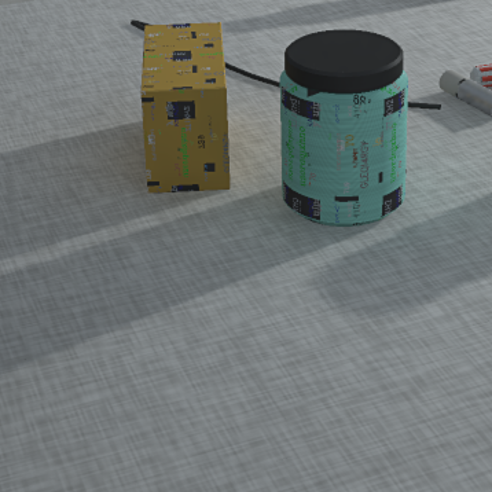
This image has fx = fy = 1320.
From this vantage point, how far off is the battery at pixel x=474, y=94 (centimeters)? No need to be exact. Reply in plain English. I'd say 104 cm.
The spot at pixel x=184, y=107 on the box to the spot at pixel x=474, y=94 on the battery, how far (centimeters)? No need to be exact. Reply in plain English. That's roughly 26 cm.
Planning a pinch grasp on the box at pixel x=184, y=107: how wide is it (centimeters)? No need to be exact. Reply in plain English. 6 cm wide.
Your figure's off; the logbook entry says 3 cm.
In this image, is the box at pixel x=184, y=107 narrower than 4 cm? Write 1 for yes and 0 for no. 1
